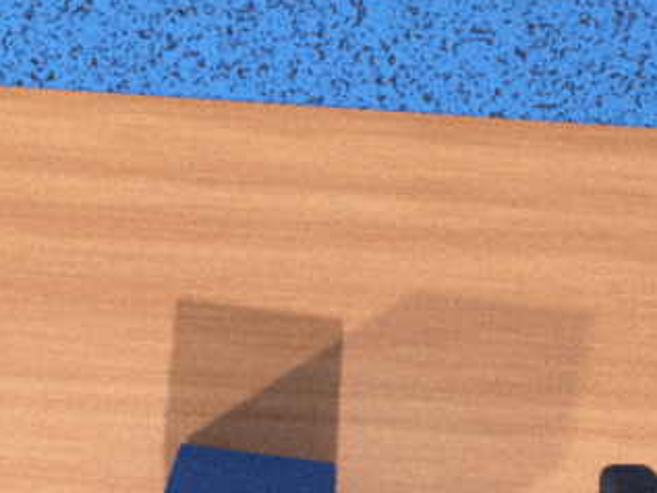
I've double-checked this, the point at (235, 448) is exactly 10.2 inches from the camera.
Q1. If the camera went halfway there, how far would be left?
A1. 5.1 inches.

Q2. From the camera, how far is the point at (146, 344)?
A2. 9.9 inches.

